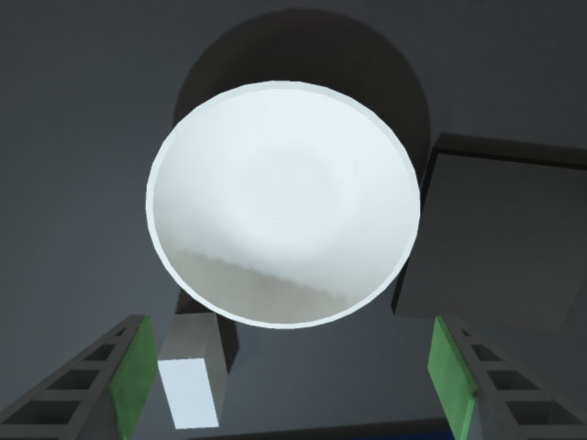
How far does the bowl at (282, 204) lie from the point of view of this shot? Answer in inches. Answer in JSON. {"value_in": 8.7}
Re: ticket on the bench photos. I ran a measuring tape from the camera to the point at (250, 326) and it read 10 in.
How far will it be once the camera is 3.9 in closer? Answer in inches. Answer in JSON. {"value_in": 6.1}
